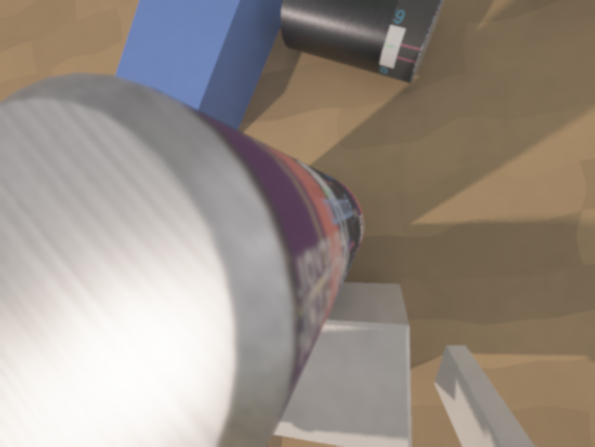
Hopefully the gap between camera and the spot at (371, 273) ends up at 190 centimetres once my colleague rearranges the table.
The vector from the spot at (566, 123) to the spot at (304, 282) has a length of 16 centimetres.
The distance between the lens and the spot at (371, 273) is 15 centimetres.
